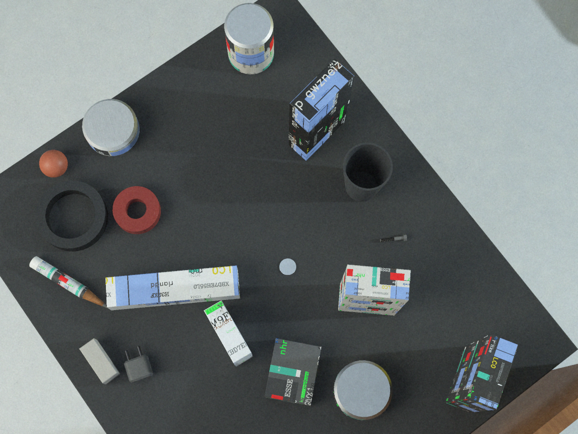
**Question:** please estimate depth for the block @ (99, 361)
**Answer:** Close to 134.6 centimetres.

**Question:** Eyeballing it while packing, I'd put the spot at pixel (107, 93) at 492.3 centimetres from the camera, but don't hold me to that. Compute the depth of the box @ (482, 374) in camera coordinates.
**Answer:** 119.7 centimetres, roughly.

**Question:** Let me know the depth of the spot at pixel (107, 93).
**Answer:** I'd say 242.1 centimetres.

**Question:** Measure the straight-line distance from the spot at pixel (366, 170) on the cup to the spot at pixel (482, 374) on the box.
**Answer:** I'd say 38.7 centimetres.

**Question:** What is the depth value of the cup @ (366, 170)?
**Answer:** About 143.4 centimetres from the camera.

